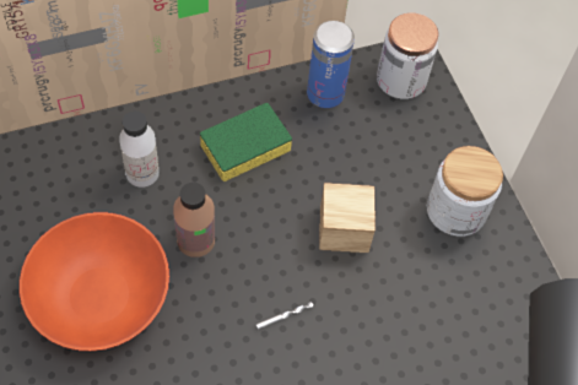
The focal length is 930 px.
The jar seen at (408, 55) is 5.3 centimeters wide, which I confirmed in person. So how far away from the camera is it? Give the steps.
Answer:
True size ≈ 5.3 cm (your figure)
Edges: (382, 49), (432, 61)
Size in pixels = √((432 − 382)² + (61 − 49)²) = 51 px
Depth = focal length × true size ÷ size in pixels = 930 × 5.3 ÷ 51 = 96.6 cm
